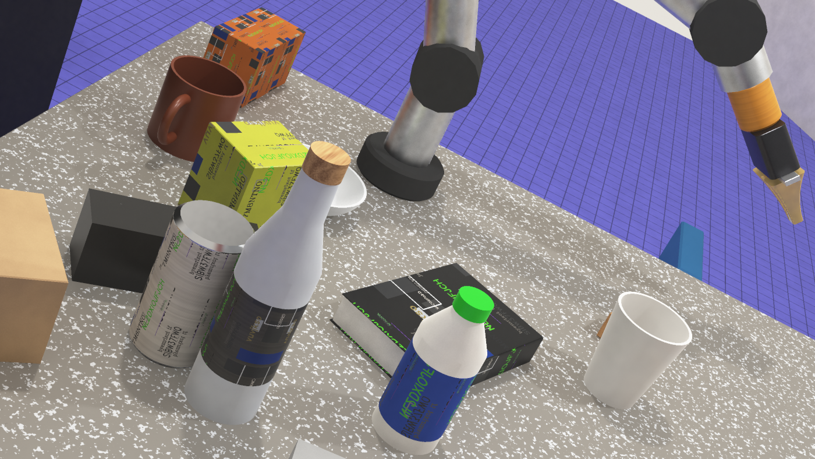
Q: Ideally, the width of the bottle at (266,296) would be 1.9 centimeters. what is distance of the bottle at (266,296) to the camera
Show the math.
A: True size ≈ 5.8 cm
Edge pixels: (236, 265), (309, 299)
Size in pixels = √((309 - 236)² + (299 - 265)²) = 81 px
Focal length ≈ 1190 px
Depth = focal length × true size / size in pixels = 1190 × 5.8 / 81 = 85.2 cm
